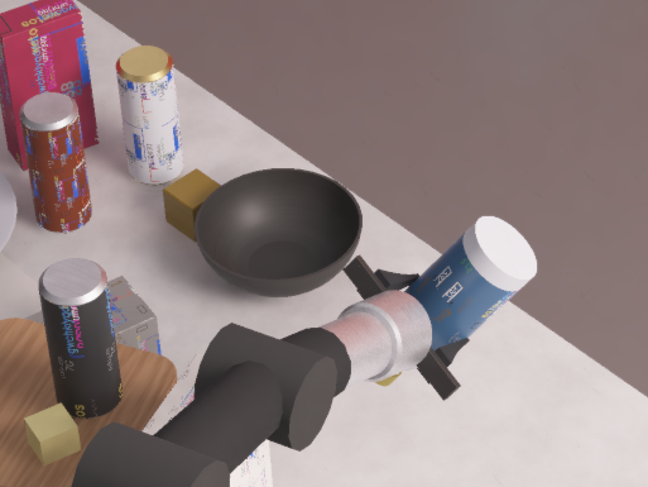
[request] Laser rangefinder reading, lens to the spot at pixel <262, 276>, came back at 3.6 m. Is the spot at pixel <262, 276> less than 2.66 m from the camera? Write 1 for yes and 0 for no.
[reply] 0
